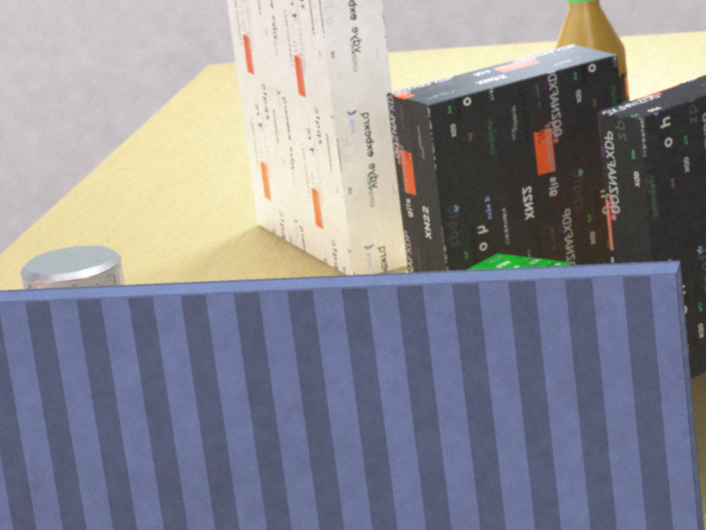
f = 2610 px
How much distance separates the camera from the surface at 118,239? roughly 232.4 centimeters
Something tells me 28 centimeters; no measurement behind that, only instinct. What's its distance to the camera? roughly 232.4 centimeters
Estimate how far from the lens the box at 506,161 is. roughly 192.6 centimeters
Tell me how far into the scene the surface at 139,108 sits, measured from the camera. roughly 513.5 centimeters
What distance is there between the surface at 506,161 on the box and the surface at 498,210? roughly 3.7 centimeters
